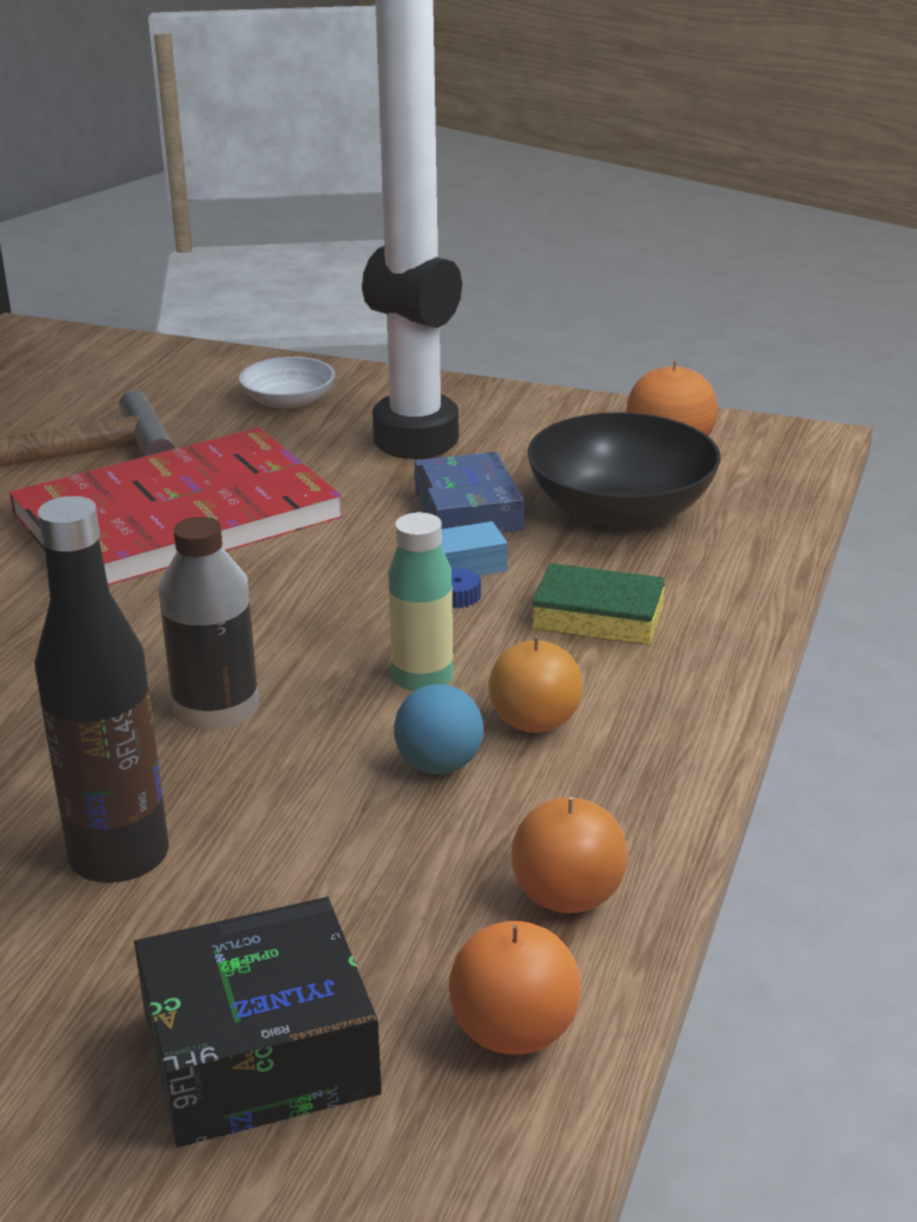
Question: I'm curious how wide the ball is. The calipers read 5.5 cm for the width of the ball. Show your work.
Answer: Actual size = 5.5 cm (as stated)
There's nothing to calculate: the width is 5.5 cm.
